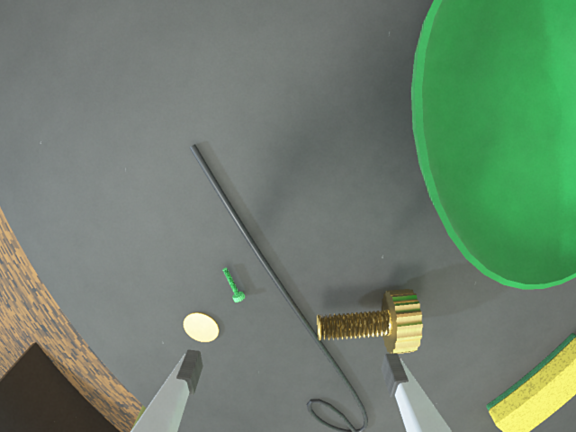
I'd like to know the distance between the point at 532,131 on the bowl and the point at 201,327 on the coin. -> about 0.246 m
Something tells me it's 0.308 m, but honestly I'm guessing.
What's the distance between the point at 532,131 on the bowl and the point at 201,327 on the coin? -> about 0.246 m
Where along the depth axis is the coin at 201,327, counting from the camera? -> about 0.2 m
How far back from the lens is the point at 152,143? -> about 0.165 m
